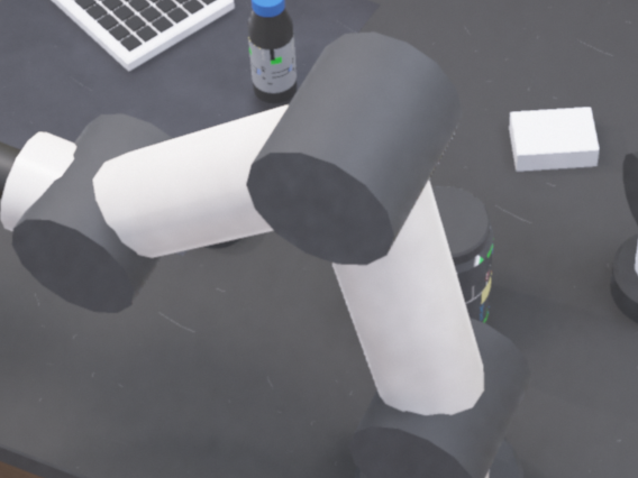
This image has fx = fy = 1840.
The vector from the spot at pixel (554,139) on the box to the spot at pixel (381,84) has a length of 22.2 in.
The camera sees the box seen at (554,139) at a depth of 66.5 in.
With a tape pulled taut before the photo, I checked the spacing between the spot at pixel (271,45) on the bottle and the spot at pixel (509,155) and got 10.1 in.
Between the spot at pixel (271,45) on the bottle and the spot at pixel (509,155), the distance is 10.1 in.
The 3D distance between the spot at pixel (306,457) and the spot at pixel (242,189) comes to 15.3 in.
